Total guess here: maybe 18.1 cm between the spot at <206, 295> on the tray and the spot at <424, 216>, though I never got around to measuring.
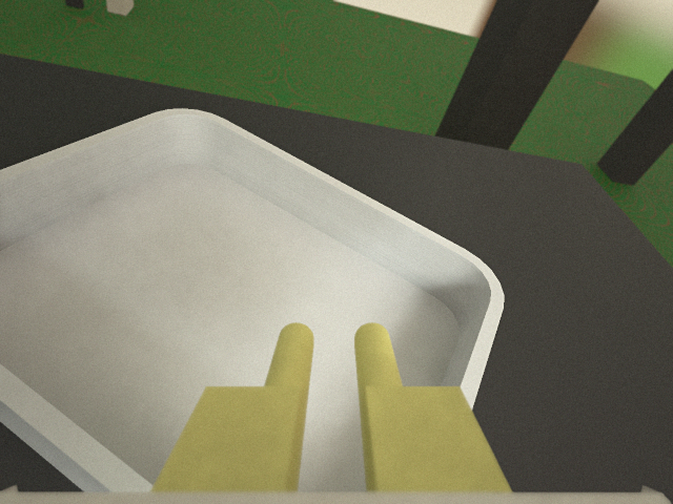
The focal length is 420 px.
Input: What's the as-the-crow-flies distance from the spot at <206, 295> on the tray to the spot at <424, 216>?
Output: 17 cm.
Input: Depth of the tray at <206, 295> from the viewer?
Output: 20.9 cm.
